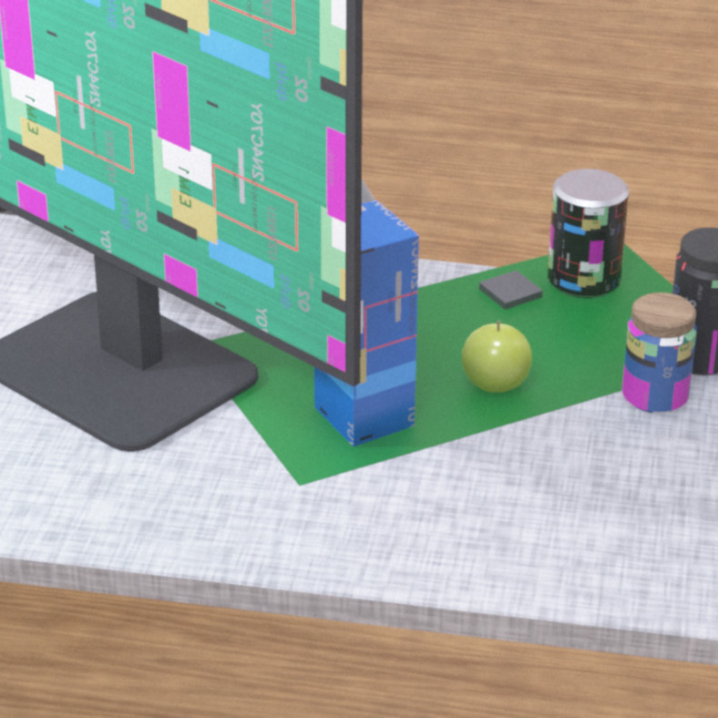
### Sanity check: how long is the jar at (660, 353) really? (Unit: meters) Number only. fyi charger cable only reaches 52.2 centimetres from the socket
0.11

